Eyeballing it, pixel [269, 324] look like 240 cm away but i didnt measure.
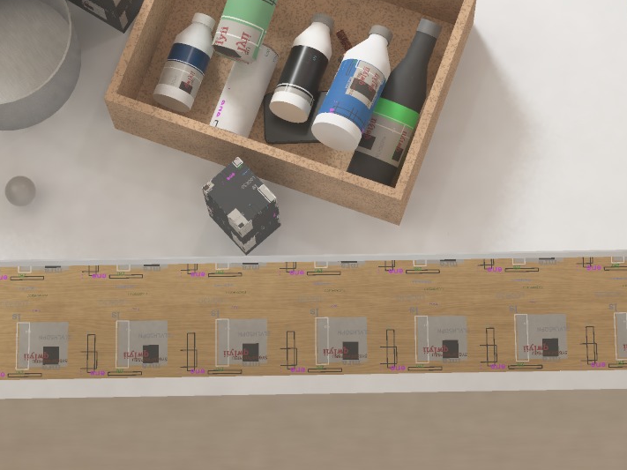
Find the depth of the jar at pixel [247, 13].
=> about 263 cm
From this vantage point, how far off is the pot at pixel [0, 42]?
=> about 276 cm
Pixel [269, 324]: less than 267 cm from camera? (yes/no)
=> no
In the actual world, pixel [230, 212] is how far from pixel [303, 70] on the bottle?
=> about 24 cm
